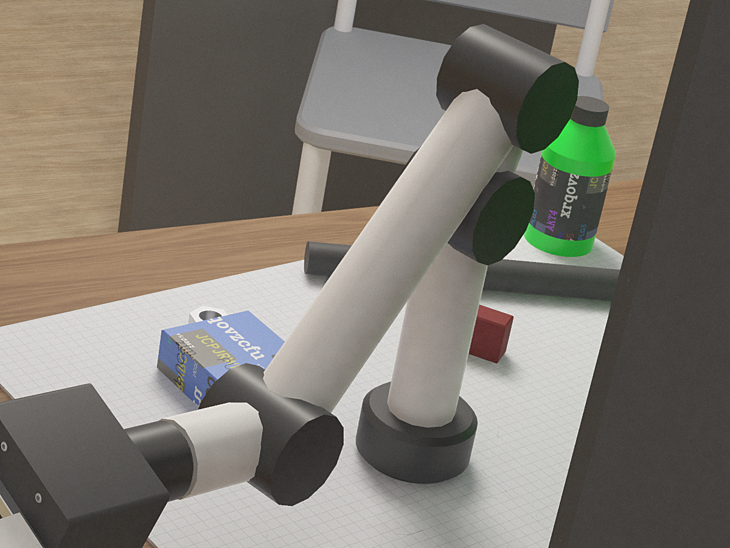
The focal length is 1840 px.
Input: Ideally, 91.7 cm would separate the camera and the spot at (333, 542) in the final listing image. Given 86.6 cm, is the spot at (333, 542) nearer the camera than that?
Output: No.
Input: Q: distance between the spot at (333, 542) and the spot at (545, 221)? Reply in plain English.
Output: The segment joining the spot at (333, 542) and the spot at (545, 221) has a length of 45.5 cm.
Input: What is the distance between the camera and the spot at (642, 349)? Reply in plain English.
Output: The range from the camera to the spot at (642, 349) is 69 cm.
